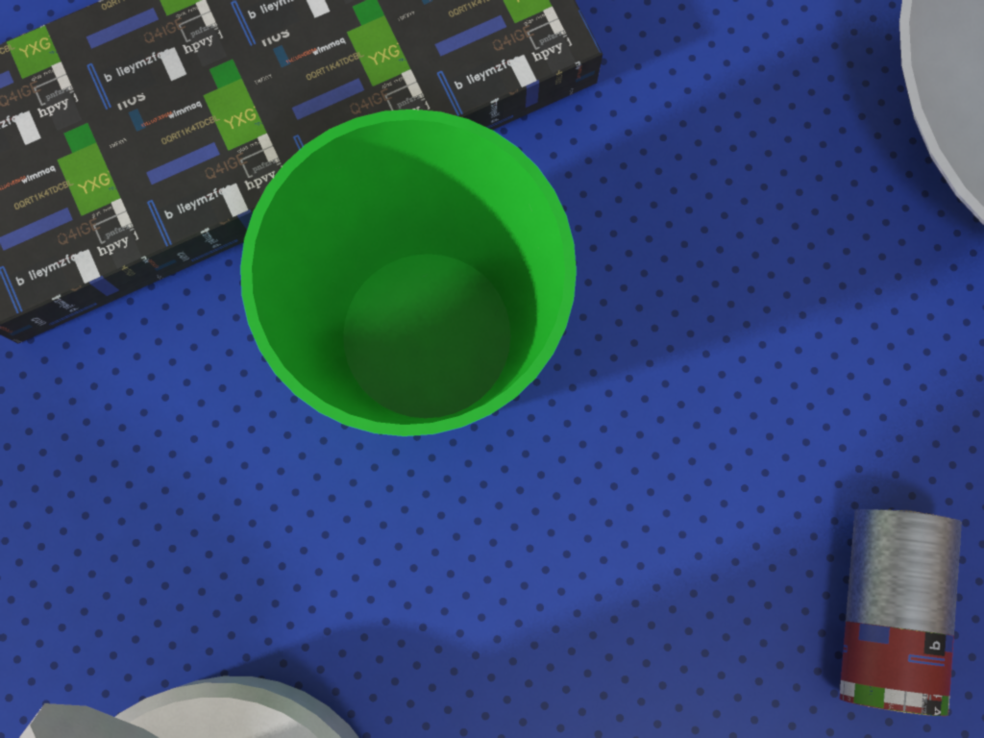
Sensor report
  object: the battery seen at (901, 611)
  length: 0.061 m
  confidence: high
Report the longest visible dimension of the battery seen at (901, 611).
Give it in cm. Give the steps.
Actual size = 6.1 cm (your figure)
There's nothing to calculate: the length is 6.1 cm.
